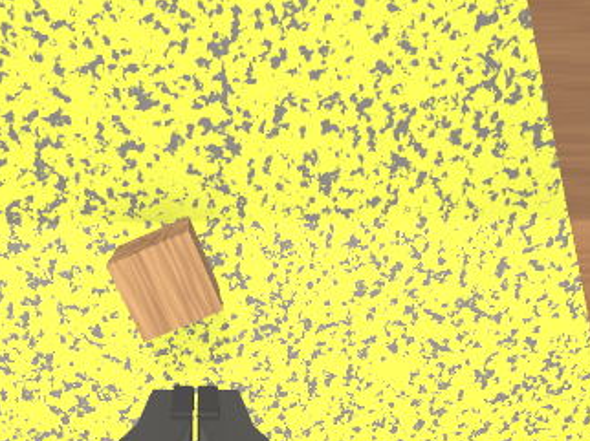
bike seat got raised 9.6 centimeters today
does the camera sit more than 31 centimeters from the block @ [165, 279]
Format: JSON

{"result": false}

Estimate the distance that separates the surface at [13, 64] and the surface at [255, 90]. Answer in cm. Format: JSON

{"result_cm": 10}

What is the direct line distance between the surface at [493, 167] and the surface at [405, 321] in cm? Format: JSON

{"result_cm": 8}

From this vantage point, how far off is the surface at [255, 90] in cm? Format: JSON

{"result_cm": 25}

